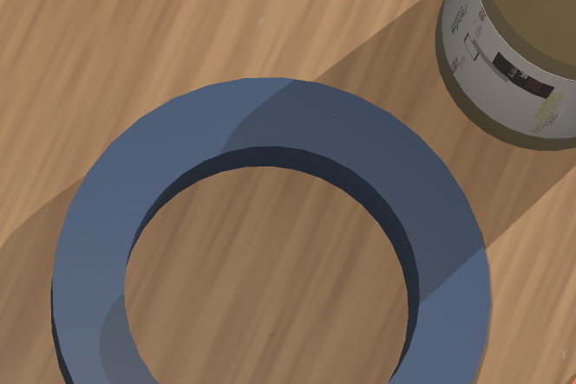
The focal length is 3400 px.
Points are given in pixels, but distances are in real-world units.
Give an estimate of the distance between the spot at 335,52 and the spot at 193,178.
54 mm
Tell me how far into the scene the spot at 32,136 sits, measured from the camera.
898 mm
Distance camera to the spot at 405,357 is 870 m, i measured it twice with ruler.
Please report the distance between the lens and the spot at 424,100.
909 mm
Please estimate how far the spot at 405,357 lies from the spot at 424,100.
78 mm
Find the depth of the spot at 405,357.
I think there's been a mix-up: it looks like 869 mm, not 870 m.
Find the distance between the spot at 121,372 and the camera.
862 mm
